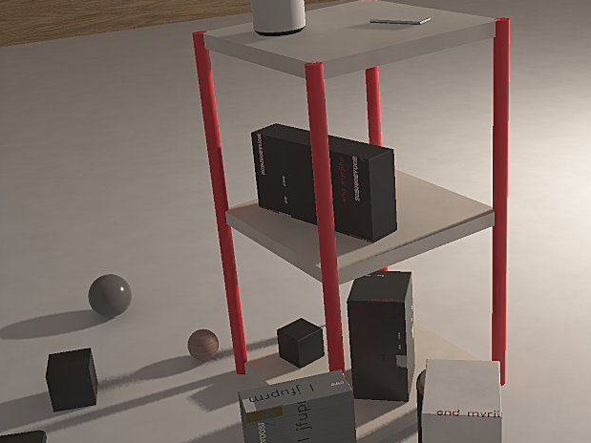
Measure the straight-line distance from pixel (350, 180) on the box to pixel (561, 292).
47.2 cm
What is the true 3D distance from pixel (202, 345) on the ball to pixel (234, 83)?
142.6 cm
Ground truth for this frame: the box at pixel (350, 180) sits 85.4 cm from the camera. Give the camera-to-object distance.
85.4 cm
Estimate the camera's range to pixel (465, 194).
150.6 cm
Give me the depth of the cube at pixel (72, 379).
100.1 cm
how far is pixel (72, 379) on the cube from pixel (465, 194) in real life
77.4 cm
